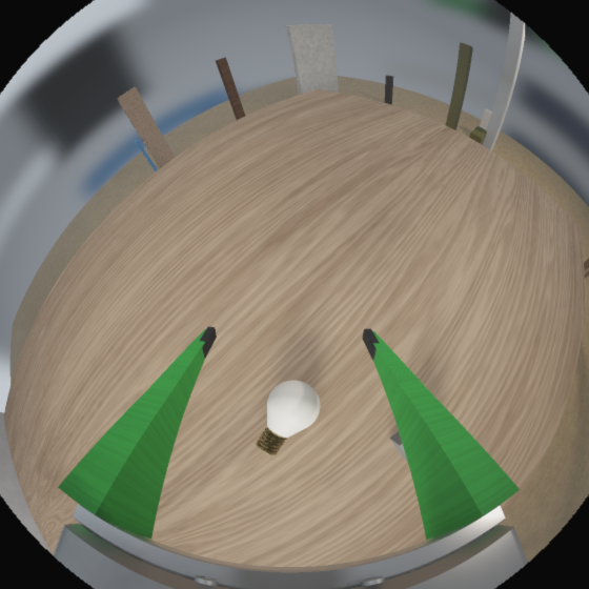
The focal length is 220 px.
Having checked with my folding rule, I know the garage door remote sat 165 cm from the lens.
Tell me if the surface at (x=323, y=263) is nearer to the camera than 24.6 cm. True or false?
True.
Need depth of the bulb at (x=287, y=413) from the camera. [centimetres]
About 11.9 cm.
